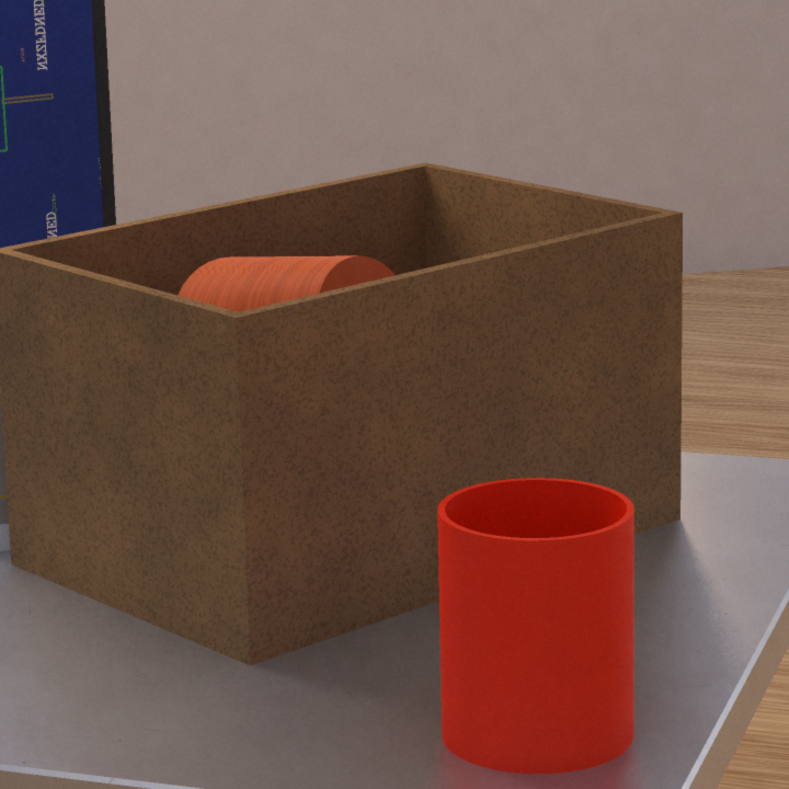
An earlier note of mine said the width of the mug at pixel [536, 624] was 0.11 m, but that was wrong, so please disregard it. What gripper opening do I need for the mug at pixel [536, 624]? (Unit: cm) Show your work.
Distance ≈ 116.5 cm
Edges: (439, 625), (632, 625)
Apparent size = 632 − 439 = 193 px
Focal length ≈ 2720 px
True size = distance × apparent size ÷ focal length = 116.5 × 193 ÷ 2720 = 8.3 cm
